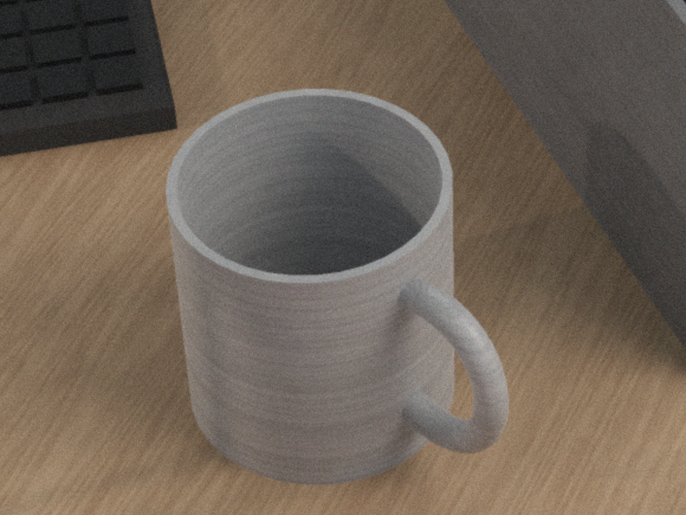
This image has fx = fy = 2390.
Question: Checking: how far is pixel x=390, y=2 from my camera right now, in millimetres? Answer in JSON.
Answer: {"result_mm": 884}

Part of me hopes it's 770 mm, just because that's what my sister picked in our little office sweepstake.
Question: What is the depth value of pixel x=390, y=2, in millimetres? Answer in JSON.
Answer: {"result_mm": 884}

